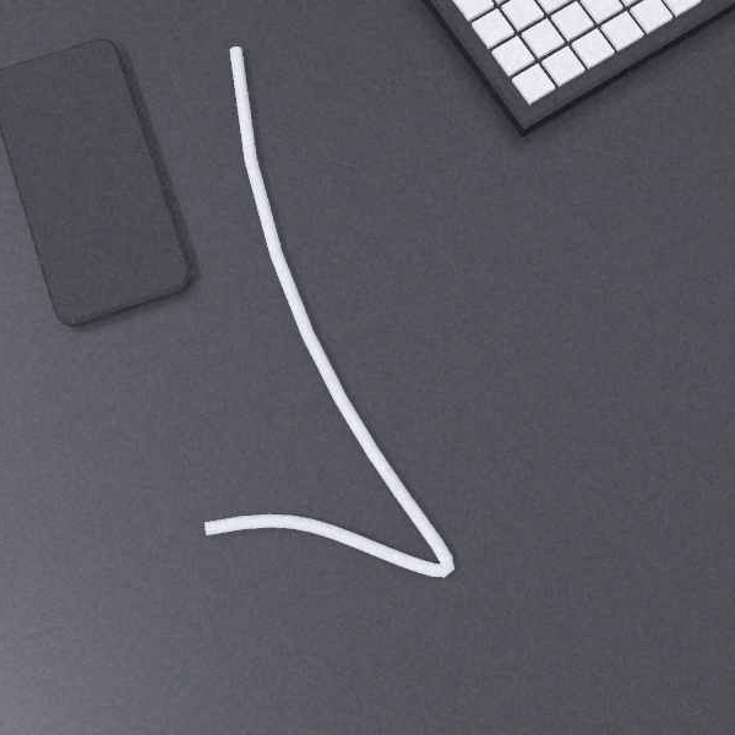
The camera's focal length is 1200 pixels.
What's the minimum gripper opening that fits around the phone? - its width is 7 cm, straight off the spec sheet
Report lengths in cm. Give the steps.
True span = 7.0 cm (given)
So the width is 7.0 cm.
